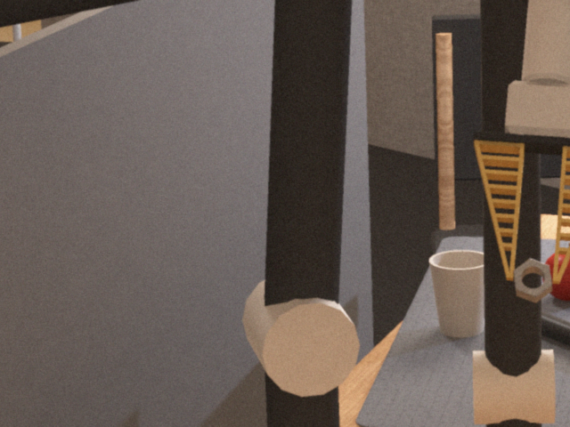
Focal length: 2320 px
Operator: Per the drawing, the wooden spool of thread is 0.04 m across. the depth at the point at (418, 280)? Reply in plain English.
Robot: Its depth is about 5.36 m.
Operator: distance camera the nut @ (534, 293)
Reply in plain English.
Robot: 1.65 m, roughly.
